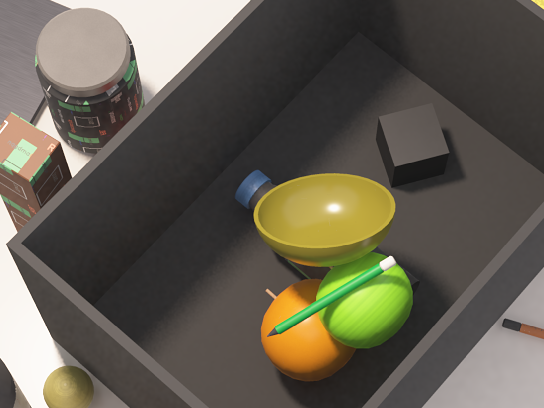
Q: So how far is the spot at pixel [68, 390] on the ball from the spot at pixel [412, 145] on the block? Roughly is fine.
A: about 34 centimeters
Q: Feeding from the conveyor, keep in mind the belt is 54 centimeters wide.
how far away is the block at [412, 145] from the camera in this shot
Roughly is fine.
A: about 126 centimeters
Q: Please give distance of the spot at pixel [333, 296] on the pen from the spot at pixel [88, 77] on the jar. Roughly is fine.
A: about 27 centimeters
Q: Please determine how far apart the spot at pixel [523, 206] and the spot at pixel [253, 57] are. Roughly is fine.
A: about 27 centimeters
